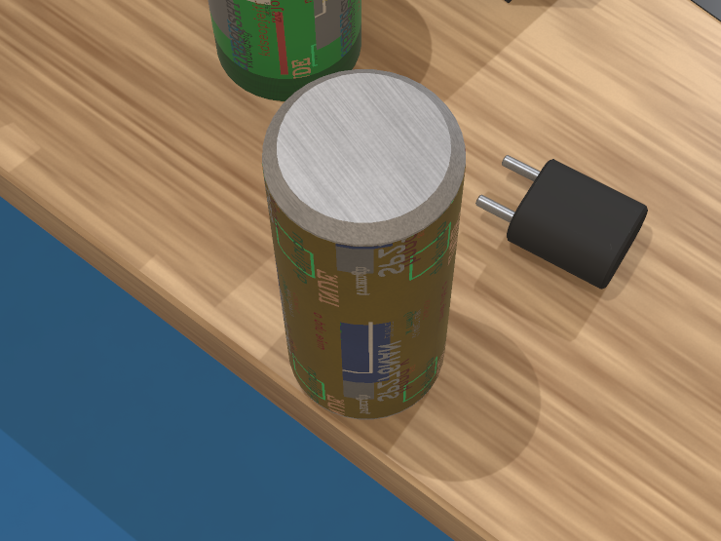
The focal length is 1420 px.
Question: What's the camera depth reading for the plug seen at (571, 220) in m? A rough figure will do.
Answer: That's 0.48 m.

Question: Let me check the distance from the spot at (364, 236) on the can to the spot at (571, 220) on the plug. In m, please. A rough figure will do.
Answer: Somewhere around 0.15 m.

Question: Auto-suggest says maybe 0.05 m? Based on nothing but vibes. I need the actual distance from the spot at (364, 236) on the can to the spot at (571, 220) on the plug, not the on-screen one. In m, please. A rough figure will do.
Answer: Straight line: 0.15 m.

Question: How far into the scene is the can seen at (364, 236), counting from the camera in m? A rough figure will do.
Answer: 0.36 m, roughly.

